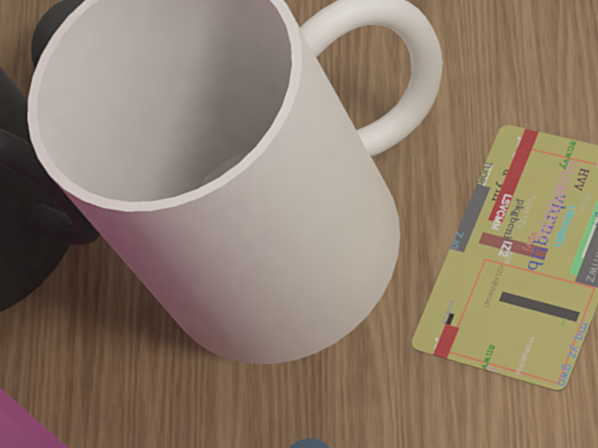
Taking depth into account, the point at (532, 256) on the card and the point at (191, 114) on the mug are 123 mm apart.
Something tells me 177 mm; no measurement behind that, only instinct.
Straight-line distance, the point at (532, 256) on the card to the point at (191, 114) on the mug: 123 mm.
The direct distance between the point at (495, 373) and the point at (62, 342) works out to 154 mm.
